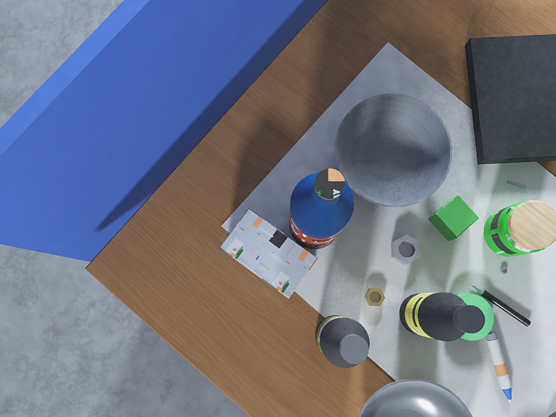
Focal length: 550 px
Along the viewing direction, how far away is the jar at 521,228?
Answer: ~73.1 cm
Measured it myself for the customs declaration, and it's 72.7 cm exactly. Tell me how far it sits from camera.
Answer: 72.7 cm
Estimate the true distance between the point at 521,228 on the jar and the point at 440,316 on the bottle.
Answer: ~18.8 cm
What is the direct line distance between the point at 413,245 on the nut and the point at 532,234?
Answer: ~16.3 cm
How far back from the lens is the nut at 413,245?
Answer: ~81.2 cm
